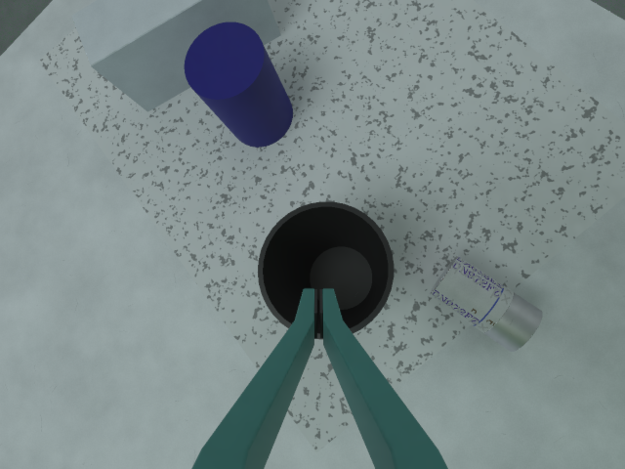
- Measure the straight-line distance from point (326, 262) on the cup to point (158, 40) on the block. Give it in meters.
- 0.207 metres.
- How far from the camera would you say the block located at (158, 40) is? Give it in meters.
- 0.289 metres.
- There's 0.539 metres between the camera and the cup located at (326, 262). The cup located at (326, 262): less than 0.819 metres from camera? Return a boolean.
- True
